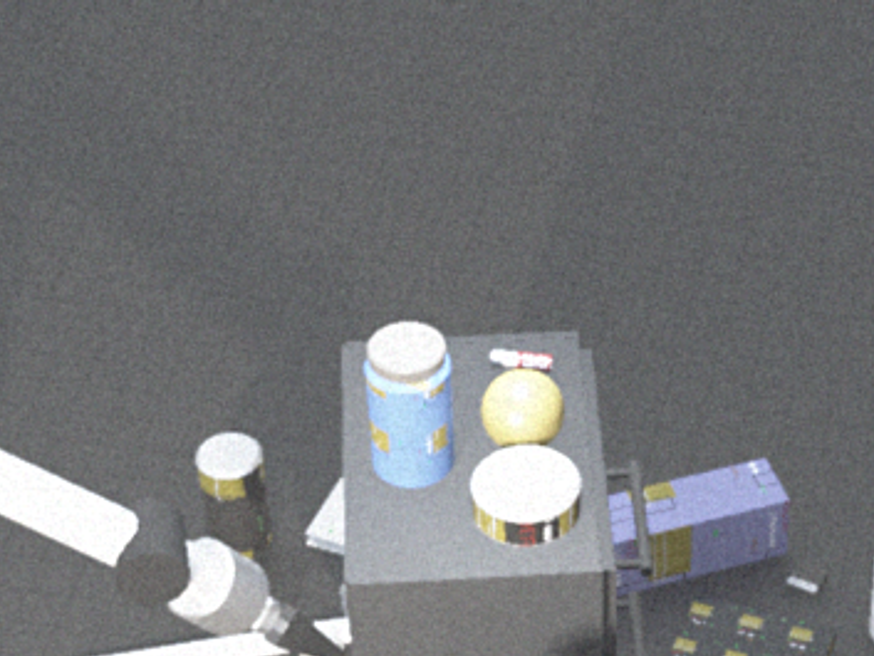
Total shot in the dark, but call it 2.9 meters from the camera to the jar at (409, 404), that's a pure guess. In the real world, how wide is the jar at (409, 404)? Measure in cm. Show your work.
Depth ≈ 217.1 cm
Edge pixels: (370, 407), (451, 402)
Span in the image = √((451 - 370)² + (407 - 402)²) = 81 px
Focal length ≈ 2810 px
Real span = depth × span in the image / focal length = 217.1 × 81 / 2810 = 6.3 cm
